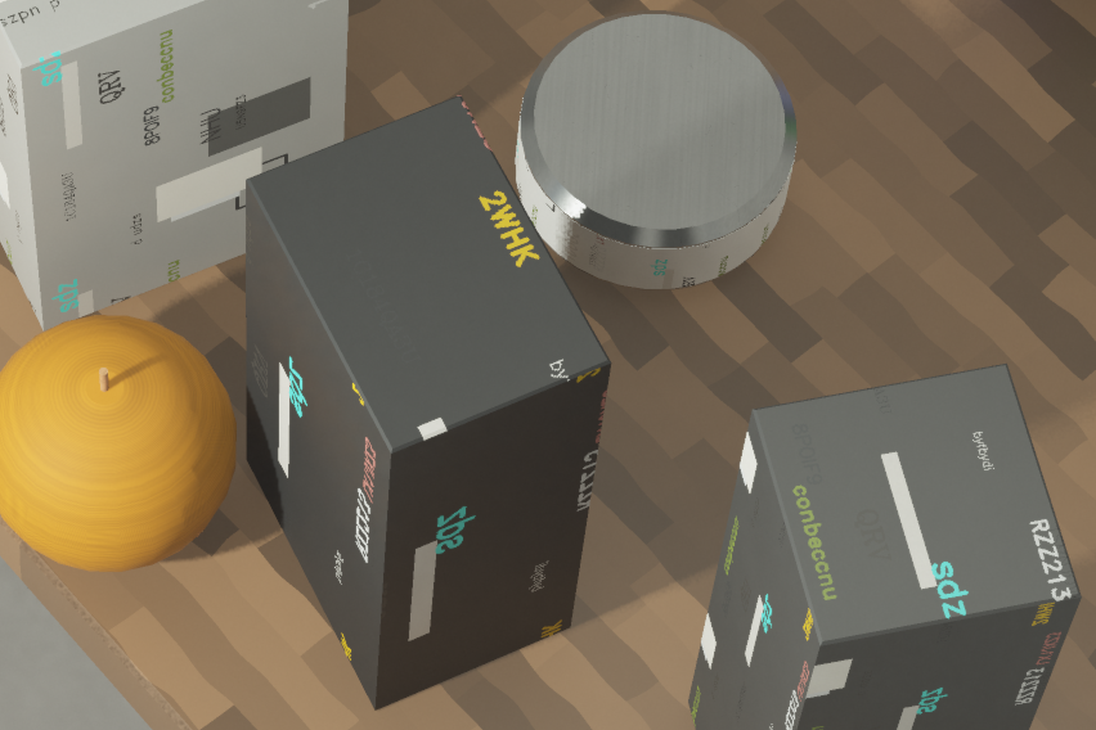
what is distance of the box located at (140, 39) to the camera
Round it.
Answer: around 121 centimeters
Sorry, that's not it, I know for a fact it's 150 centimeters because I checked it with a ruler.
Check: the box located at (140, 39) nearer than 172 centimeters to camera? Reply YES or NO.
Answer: YES
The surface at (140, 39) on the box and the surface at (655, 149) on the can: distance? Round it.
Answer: around 24 centimeters
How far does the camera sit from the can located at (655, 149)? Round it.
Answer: around 164 centimeters
